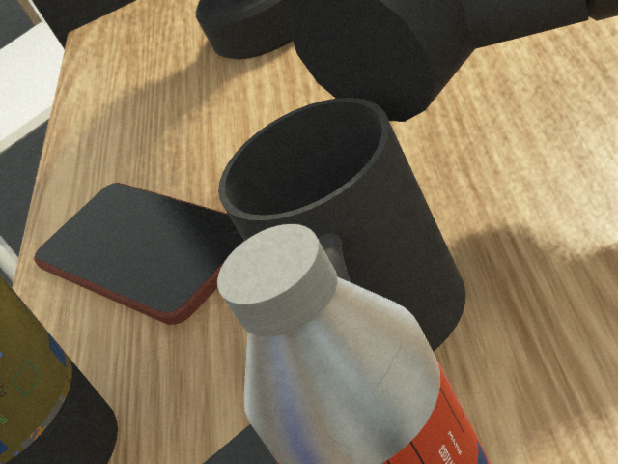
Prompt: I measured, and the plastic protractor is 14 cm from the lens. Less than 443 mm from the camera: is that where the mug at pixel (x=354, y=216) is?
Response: Yes.

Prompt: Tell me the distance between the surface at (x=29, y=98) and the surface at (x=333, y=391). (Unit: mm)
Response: 1775

